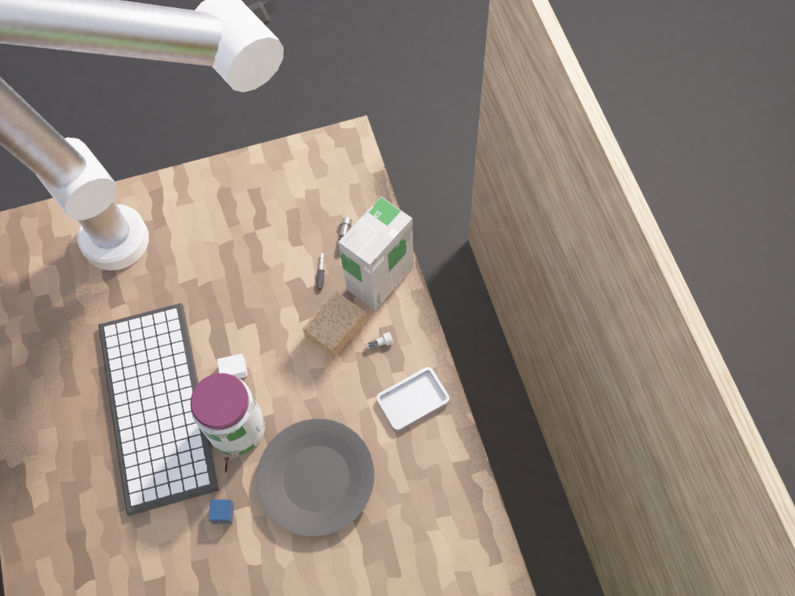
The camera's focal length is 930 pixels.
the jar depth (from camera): 4 feet
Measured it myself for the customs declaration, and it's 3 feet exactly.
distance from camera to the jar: 3 feet
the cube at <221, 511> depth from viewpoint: 3 feet
